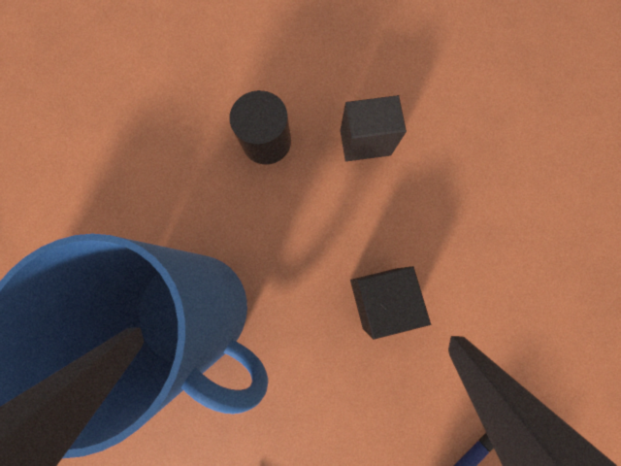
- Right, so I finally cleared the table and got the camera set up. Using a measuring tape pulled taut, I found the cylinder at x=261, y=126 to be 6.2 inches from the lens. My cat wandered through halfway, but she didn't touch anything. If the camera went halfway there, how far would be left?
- 3.1 inches
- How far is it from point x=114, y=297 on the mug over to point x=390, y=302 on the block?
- 5.6 inches
